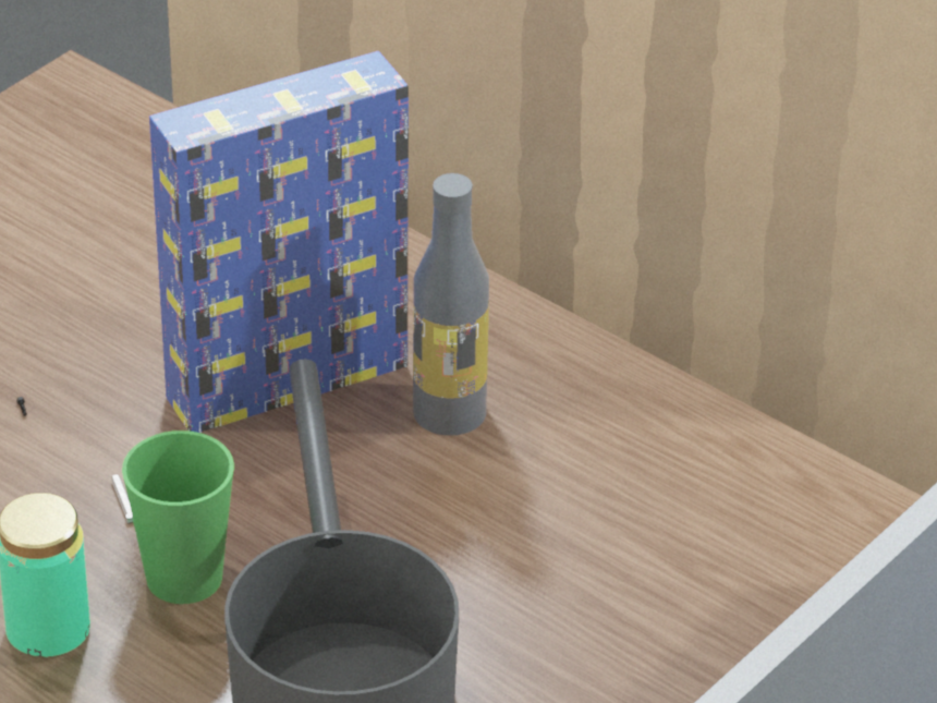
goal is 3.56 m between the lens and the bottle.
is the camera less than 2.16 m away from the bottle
no
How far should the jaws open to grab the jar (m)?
The true width of the jar is 0.06 m.
